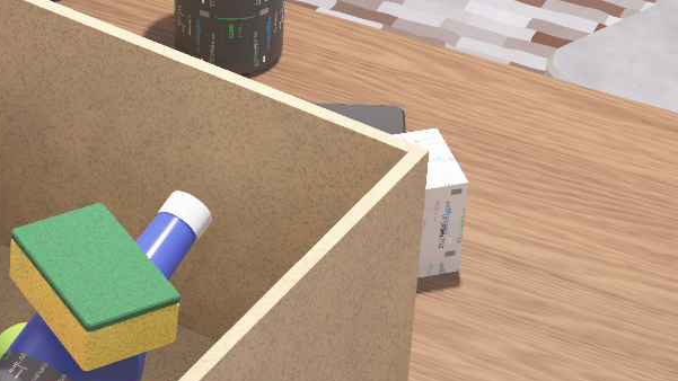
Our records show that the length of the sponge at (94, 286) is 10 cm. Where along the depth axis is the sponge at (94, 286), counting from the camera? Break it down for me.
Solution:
True size ≈ 10.0 cm (your figure)
Edges: (43, 219), (146, 351)
Apparent size = √((146 - 43)² + (351 - 219)²) = 167 px
Focal length ≈ 2360 px
Depth = focal length × true size / apparent size = 2360 × 10.0 / 167 = 141.3 cm
